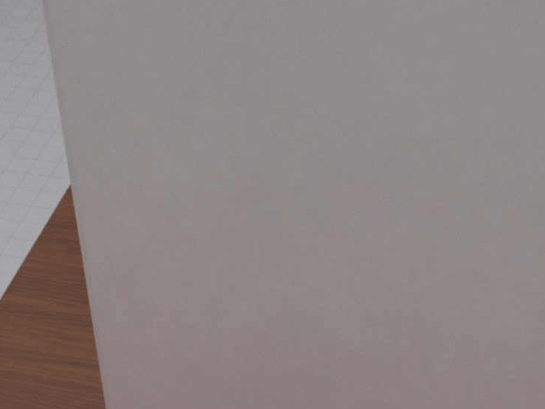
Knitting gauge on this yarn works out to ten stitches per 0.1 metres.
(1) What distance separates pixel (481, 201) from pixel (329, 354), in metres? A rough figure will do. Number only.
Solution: 0.09
